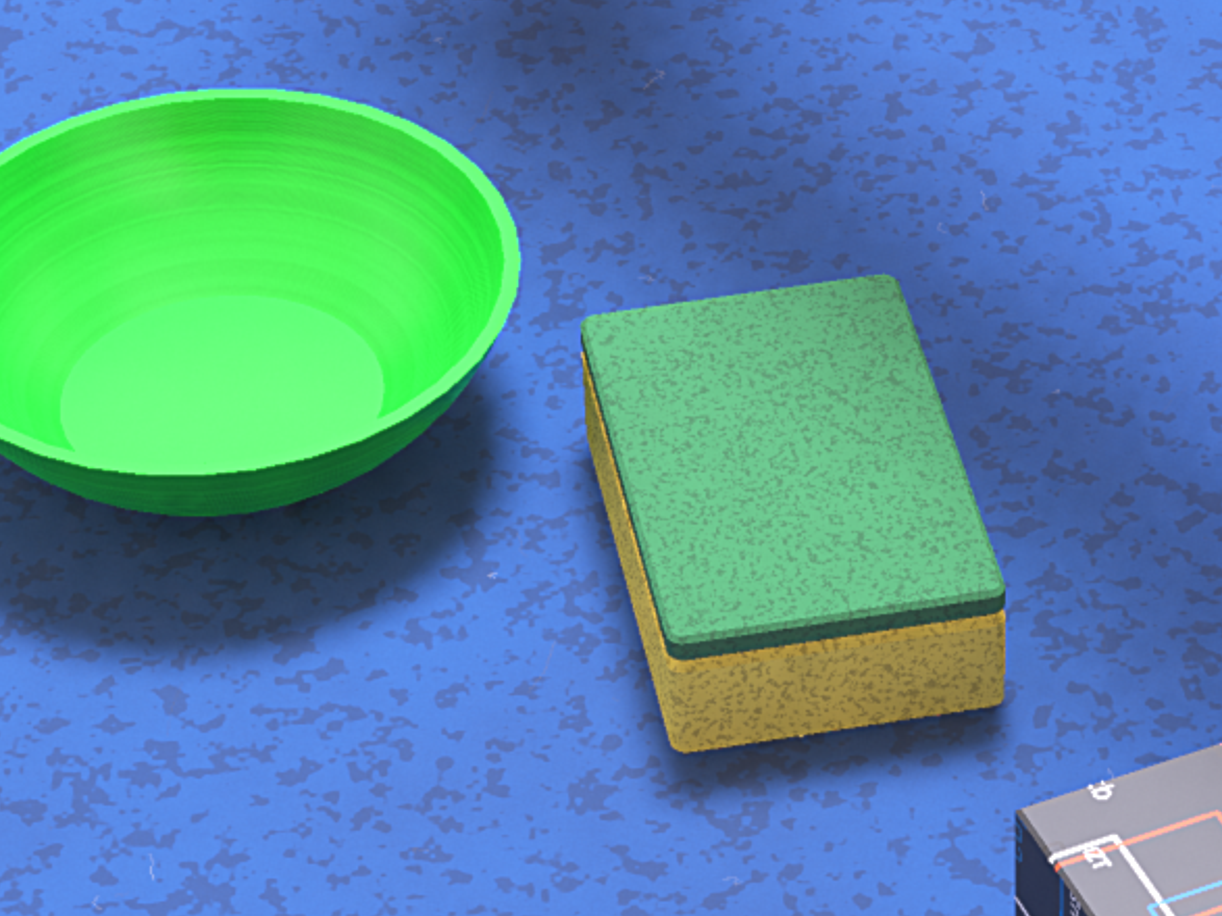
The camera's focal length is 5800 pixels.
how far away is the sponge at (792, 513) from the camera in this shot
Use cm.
106.3 cm
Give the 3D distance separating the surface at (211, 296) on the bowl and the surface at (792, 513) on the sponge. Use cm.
15.5 cm
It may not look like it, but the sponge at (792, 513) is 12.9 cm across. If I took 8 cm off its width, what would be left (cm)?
4.9 cm
